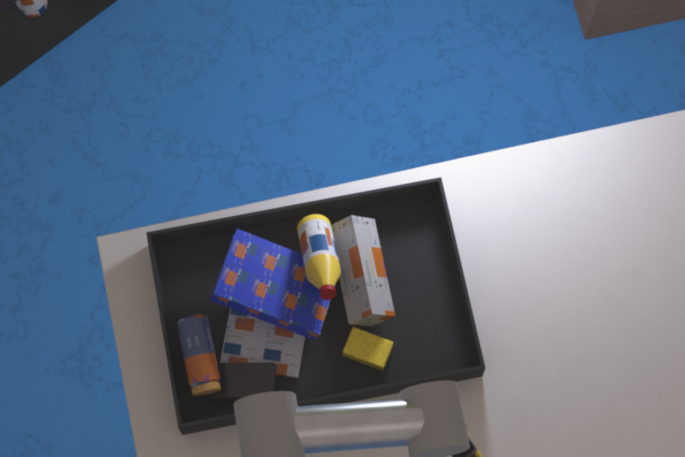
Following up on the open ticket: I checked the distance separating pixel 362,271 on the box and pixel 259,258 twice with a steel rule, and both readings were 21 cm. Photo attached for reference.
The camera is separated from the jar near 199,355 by 300 cm.
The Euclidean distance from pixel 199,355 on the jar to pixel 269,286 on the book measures 20 cm.
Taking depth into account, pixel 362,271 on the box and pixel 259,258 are 21 cm apart.
